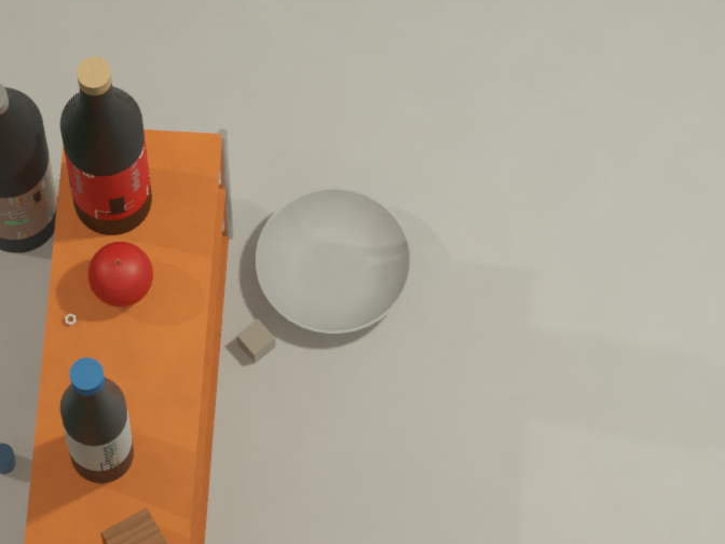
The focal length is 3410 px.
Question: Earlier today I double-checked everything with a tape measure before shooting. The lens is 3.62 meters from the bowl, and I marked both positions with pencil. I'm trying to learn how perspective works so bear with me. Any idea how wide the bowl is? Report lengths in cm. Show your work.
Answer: Distance ≈ 362.0 cm (your figure)
Opposite edges: (256, 260), (411, 260)
Size in pixels = 411 − 256 = 155 px
Physical size = distance × size in pixels ÷ focal length = 362.0 × 155 ÷ 3410 = 16.5 cm
